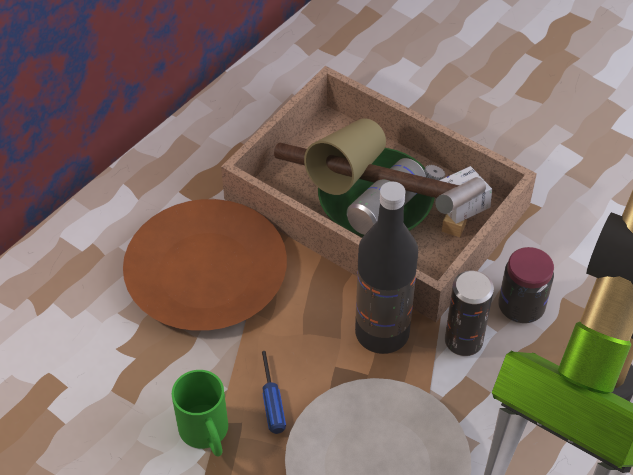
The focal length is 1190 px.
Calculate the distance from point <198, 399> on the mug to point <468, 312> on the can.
0.37 meters
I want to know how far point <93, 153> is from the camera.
1.91 meters
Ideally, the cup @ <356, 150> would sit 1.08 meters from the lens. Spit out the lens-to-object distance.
1.69 meters
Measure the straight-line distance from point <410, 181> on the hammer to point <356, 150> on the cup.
0.09 meters
